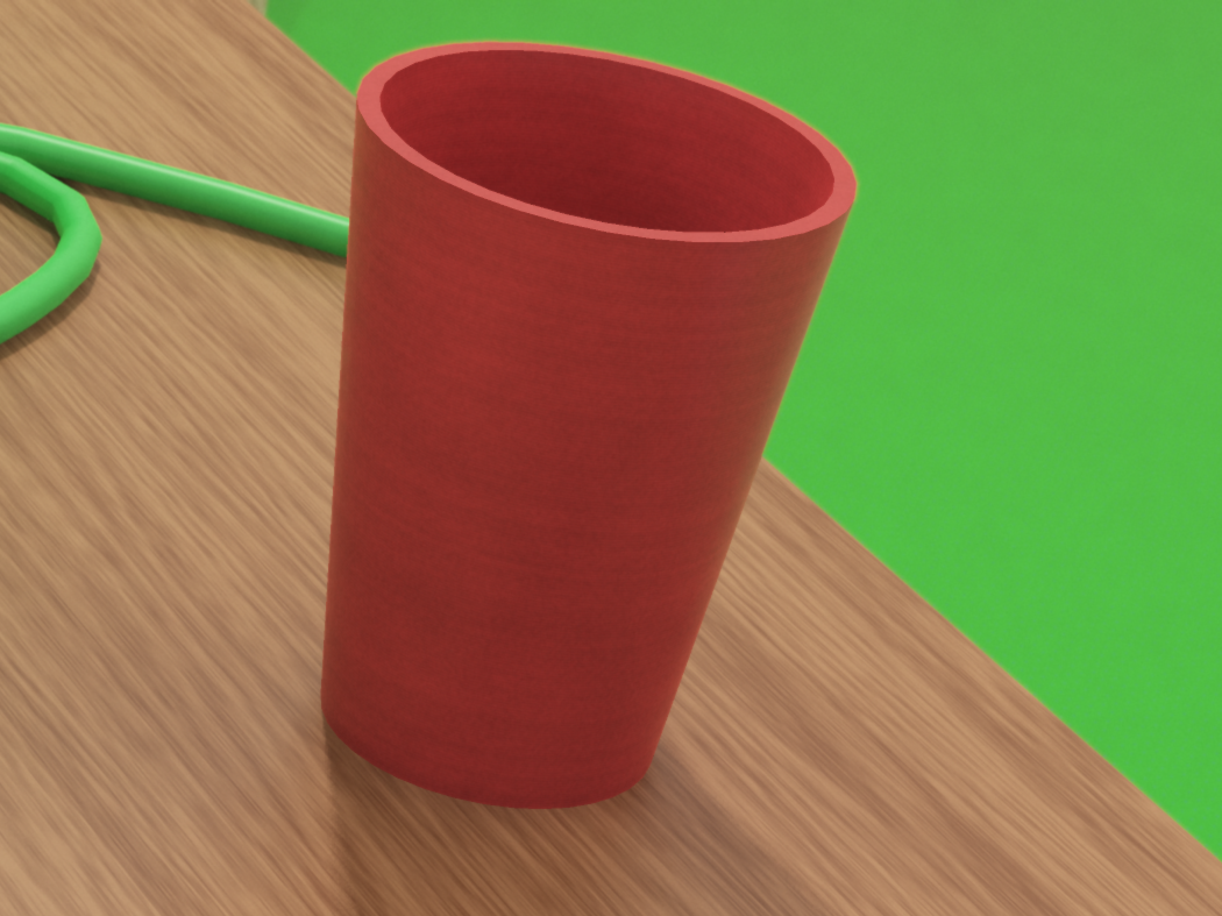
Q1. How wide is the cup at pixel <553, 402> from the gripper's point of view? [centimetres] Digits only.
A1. 5.6

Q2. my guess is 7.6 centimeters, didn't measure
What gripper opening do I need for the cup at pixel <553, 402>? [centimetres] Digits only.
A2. 5.6

